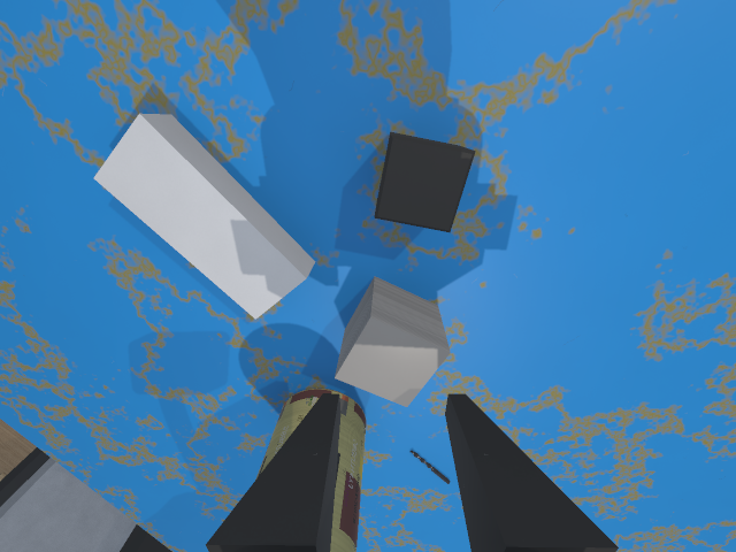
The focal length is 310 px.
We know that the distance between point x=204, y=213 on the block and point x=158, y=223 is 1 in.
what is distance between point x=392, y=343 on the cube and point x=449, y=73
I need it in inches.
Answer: Around 4.9 in.
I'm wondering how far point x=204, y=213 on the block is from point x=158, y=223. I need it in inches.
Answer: 1 in.
